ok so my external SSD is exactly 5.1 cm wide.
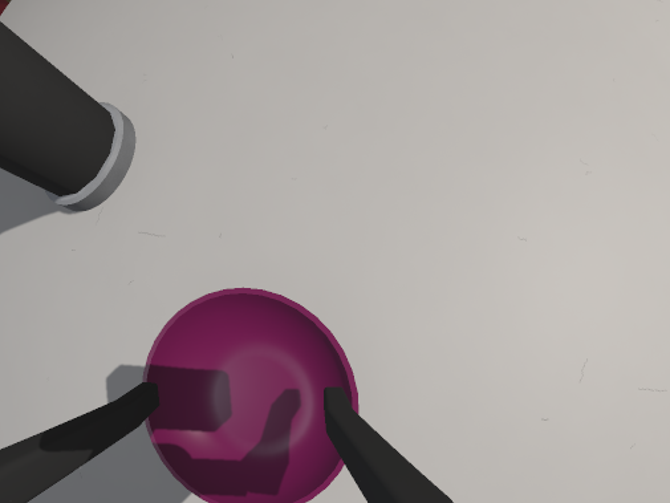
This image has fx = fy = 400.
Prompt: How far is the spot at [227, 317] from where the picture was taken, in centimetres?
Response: 21.6 cm

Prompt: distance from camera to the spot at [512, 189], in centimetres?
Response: 22.2 cm

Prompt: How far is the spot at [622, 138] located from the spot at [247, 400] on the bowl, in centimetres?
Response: 29.4 cm

